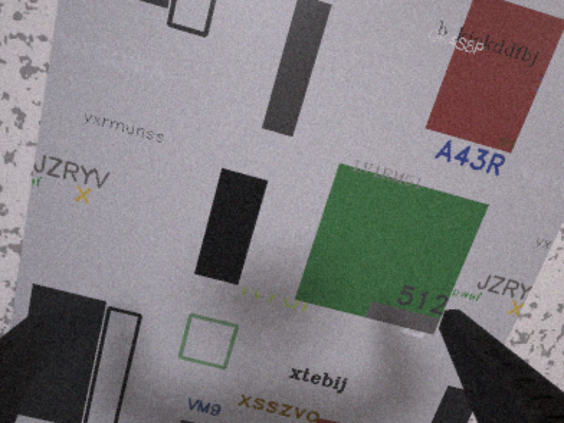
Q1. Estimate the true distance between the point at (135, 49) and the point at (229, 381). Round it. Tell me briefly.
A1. Around 15 centimetres, point to point.

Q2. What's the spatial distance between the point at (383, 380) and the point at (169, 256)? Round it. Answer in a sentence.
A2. It comes to 11 centimetres.

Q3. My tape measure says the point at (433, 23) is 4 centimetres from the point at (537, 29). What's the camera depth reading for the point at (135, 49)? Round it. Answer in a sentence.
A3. The depth is 14 centimetres.

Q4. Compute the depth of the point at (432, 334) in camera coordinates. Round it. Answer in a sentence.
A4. It's 19 centimetres away.

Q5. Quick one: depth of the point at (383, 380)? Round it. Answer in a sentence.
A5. It's 19 centimetres away.

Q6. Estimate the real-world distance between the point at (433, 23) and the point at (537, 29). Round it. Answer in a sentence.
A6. That's given as 4 centimetres.

